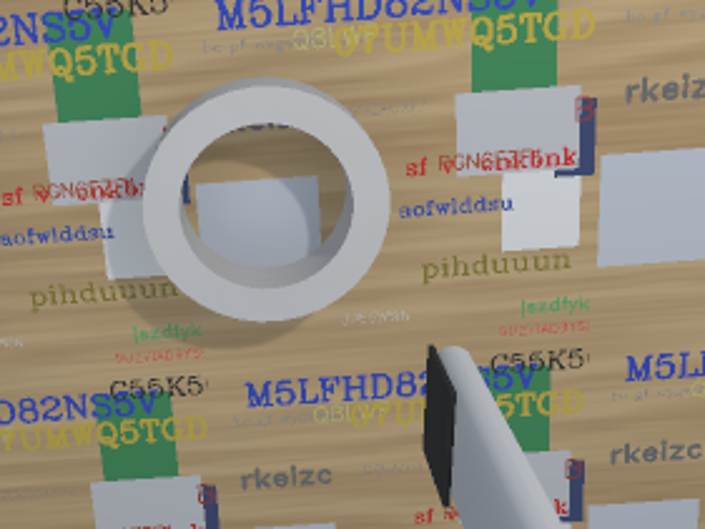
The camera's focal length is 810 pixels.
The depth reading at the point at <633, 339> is 43.2 centimetres.
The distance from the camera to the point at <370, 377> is 42 centimetres.
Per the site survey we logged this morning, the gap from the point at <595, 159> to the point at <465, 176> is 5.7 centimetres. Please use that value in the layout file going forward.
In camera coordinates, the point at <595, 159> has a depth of 37.1 centimetres.
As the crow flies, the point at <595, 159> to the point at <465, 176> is 5.7 centimetres.
